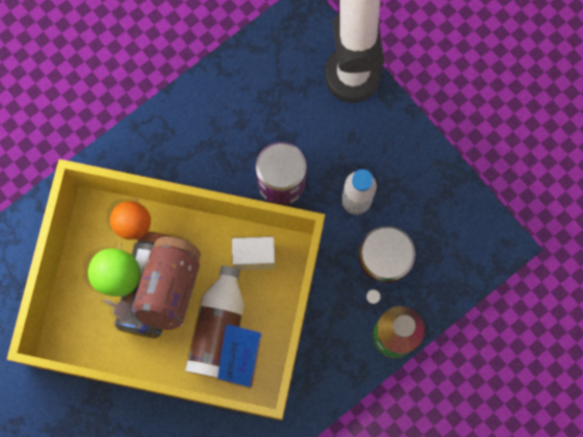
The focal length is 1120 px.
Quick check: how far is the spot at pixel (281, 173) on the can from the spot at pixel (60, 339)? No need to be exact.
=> 0.4 m
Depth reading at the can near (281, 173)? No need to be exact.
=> 1.7 m
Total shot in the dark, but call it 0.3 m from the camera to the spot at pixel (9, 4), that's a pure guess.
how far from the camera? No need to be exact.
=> 2.6 m
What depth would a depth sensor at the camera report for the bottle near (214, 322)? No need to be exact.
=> 1.7 m
